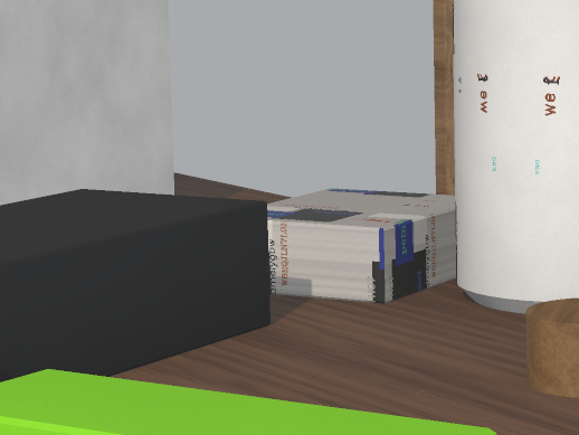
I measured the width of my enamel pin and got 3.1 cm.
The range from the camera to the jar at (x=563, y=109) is 75.6 cm.
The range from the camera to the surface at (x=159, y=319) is 71.5 cm.
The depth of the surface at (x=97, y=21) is 93.2 cm.
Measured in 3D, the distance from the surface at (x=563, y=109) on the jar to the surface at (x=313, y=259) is 11.7 cm.
